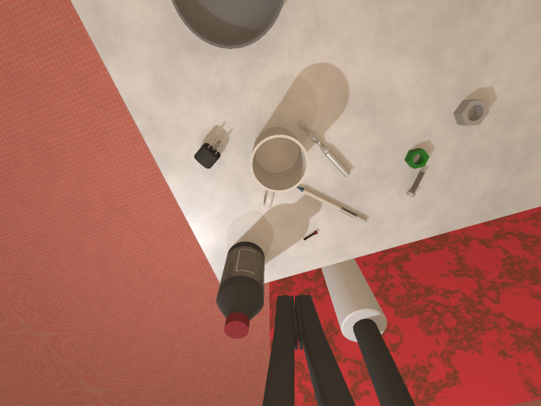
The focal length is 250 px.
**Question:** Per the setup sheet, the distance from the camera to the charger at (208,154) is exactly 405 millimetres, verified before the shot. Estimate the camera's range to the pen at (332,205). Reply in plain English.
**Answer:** The camera depth at the pen at (332,205) is 475 millimetres.

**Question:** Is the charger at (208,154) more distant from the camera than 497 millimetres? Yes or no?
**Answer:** No.

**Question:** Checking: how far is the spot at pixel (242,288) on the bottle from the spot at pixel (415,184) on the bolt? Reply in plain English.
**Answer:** A string stretched from the spot at pixel (242,288) on the bottle to the spot at pixel (415,184) on the bolt would measure 361 millimetres.

